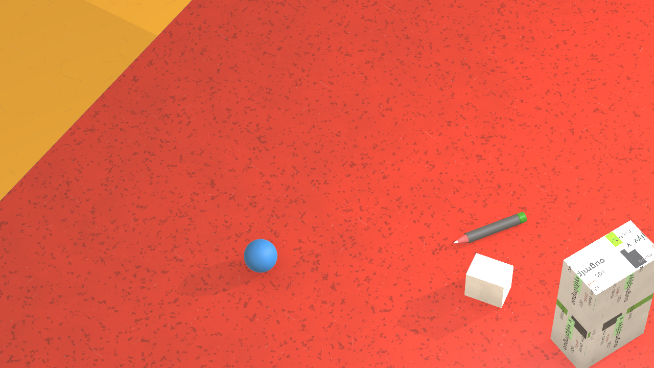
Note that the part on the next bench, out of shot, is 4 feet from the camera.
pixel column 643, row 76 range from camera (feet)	7
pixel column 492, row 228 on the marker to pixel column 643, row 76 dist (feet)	1
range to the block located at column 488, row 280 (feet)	6
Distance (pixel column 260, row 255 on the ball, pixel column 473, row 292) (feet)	1
